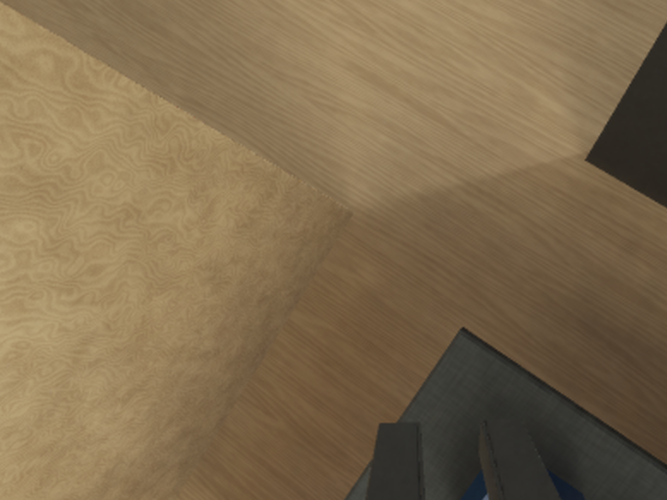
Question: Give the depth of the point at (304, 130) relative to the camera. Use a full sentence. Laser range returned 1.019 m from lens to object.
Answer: The point at (304, 130) sits 1.019 m from the camera.

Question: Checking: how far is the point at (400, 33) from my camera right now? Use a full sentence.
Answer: The camera depth at the point at (400, 33) is 0.968 m.

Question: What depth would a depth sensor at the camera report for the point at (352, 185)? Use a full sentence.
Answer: Seen from the camera, the point at (352, 185) lies at a depth of 0.971 m.

